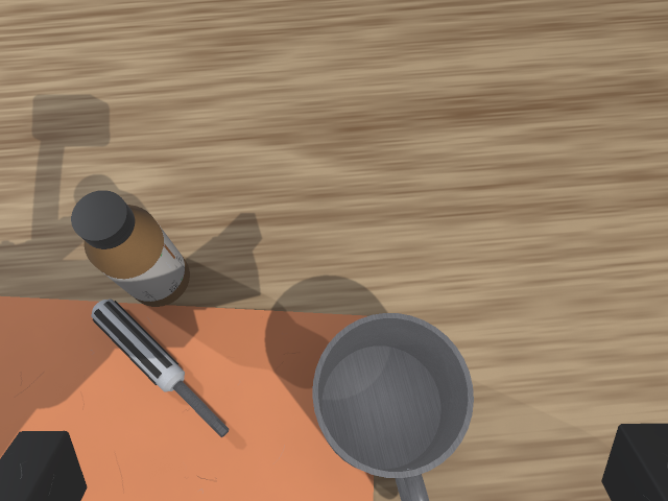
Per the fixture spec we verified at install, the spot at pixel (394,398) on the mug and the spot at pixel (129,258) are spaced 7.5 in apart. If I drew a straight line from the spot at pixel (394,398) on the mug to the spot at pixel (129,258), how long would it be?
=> 7.5 in
